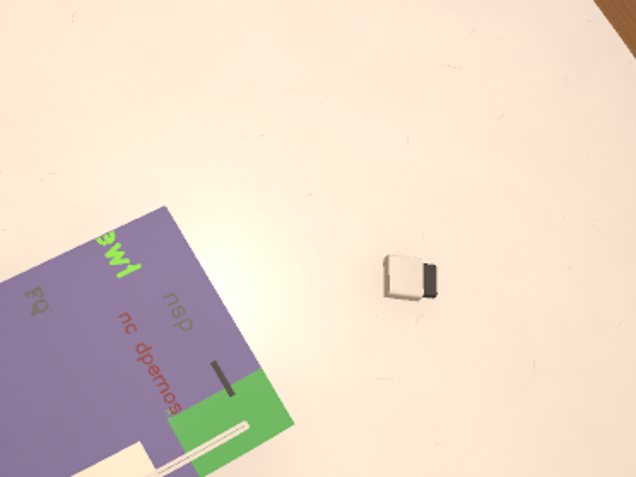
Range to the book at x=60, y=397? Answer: 0.304 m.
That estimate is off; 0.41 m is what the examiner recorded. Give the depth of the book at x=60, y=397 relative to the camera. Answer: 0.41 m.
